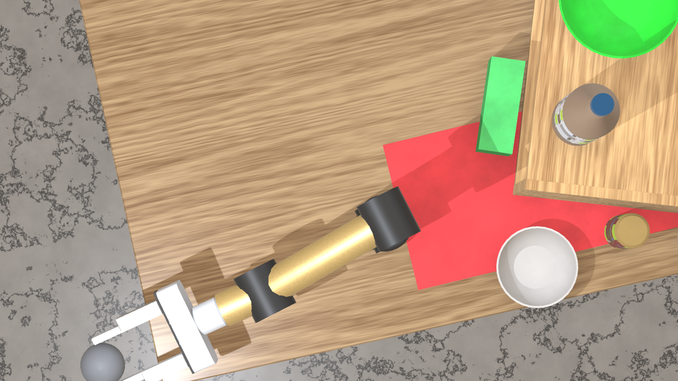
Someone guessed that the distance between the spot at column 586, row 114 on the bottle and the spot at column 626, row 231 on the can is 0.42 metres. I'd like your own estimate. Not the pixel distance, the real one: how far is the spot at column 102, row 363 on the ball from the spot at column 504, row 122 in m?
Approx. 0.72 metres.
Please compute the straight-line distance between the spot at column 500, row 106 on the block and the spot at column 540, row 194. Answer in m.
Approx. 0.16 metres.
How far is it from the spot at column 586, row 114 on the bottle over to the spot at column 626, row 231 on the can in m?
Approx. 0.37 metres.
